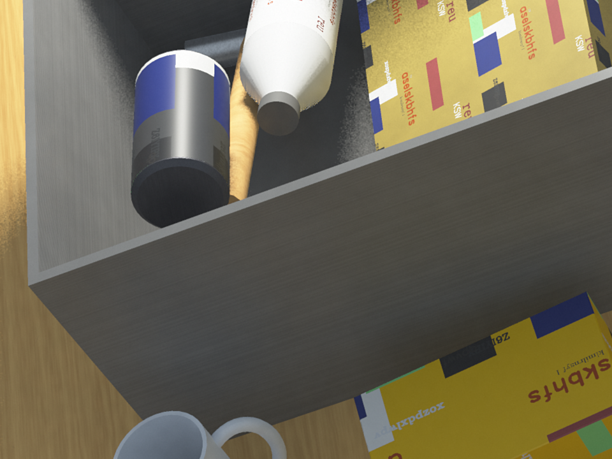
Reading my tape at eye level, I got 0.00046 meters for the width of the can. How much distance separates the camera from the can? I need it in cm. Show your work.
0.00046 meters can't be right, so I'll go by the picture.
Physical span ≈ 6.5 cm
Endpoints: (132, 138), (229, 138)
Apparent span = 229 − 132 = 97 px
Focal length ≈ 2840 px
Distance = focal length × physical span / apparent span = 2840 × 6.5 / 97 = 190.3 cm
